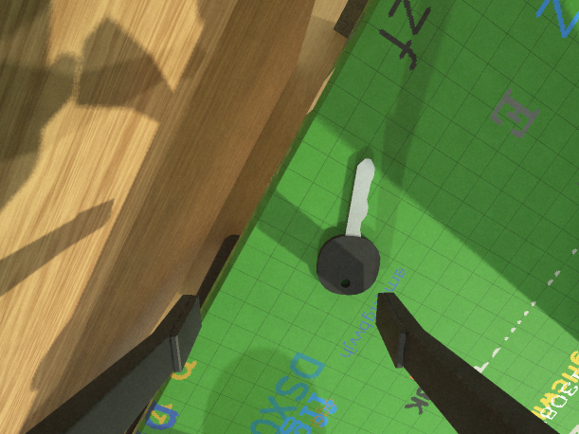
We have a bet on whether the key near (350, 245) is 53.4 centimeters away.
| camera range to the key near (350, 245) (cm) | 12.8 |
